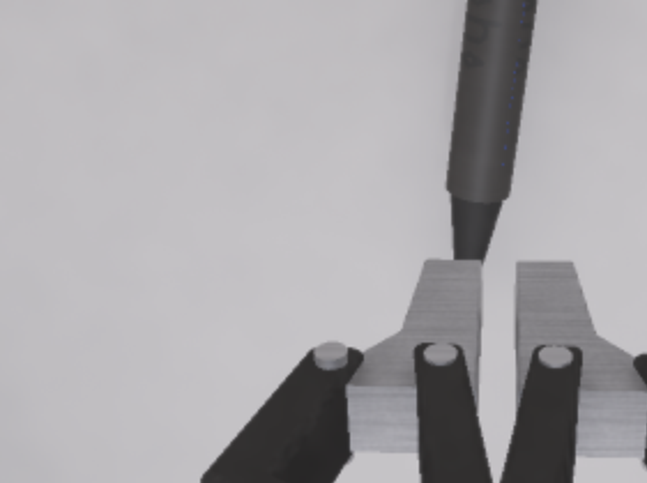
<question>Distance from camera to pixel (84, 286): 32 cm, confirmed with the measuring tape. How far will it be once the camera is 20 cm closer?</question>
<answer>12 cm</answer>
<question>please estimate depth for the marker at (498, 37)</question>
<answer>24 cm</answer>
